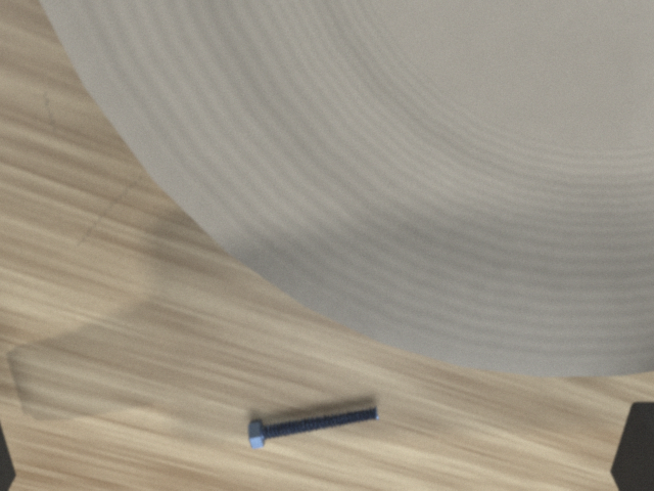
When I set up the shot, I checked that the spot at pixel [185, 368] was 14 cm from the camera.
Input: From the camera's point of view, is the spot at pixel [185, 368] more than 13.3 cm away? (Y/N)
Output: Y.
